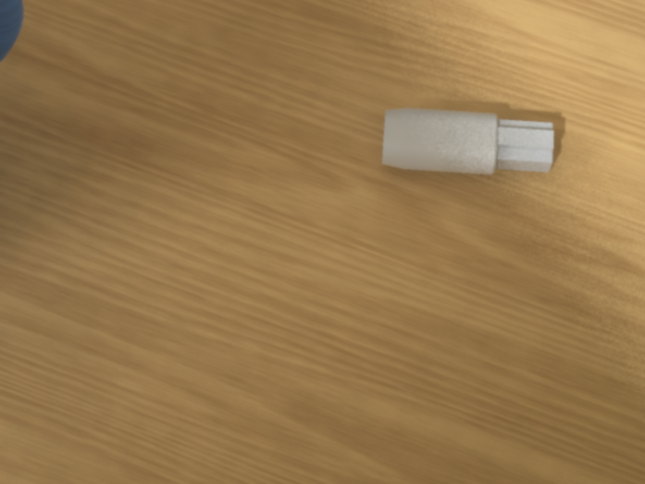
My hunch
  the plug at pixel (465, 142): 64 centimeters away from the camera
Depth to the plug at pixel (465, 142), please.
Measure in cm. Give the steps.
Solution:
Actual size ≈ 1.6 cm
Edges: (466, 172), (470, 112)
Size in pixels = √((470 − 466)² + (172 − 112)²) = 60 px
Focal length ≈ 1220 px
Depth = focal length × actual size / size in pixels = 1220 × 1.6 / 60 = 32.5 cm
